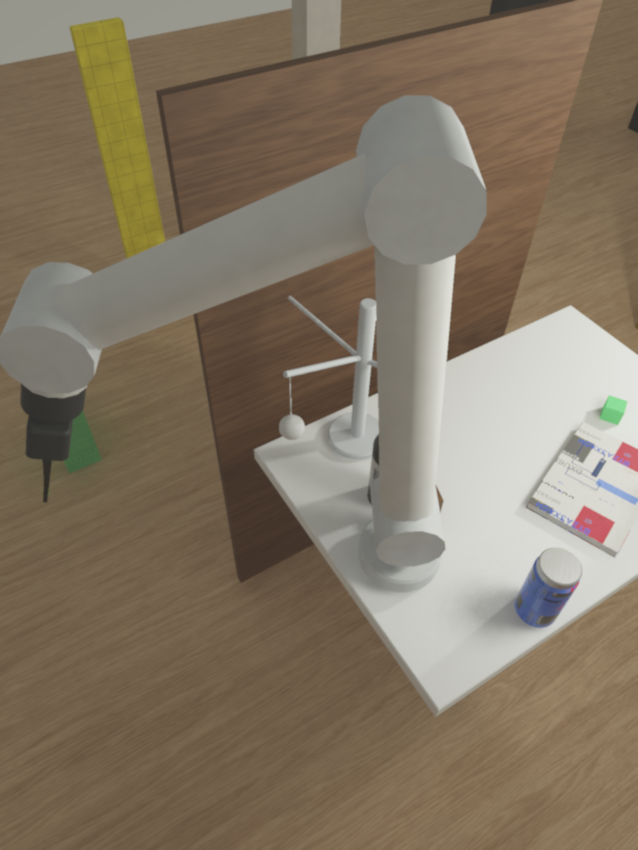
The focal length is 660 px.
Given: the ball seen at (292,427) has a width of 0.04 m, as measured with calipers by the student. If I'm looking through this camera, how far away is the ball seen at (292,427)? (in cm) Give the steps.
True size = 4.0 cm (from the question)
Edges: (279, 427), (304, 427)
Apparent size = 304 - 279 = 25 px
Depth = focal length × true size / apparent size = 660 × 4.0 / 25 = 105.6 cm
